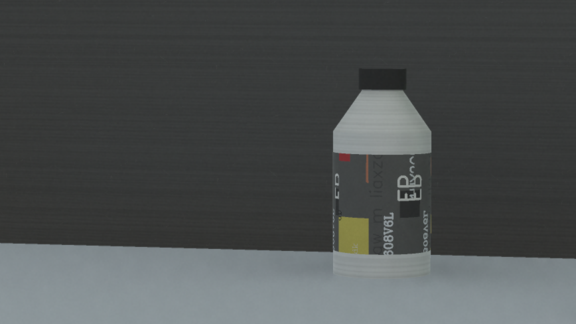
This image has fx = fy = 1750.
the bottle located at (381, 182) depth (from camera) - 42.4 inches
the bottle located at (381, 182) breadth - 2.4 inches
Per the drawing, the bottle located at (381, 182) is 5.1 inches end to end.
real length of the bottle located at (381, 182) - 5.1 inches
